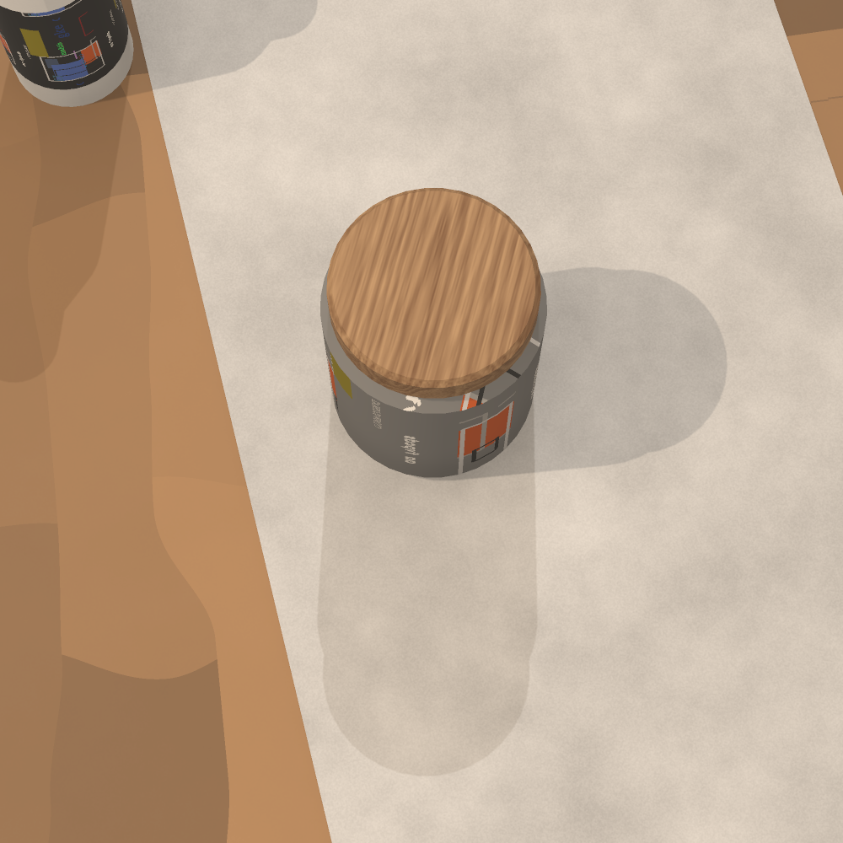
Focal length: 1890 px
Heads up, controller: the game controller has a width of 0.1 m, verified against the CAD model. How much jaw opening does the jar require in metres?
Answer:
About 0.074 m.
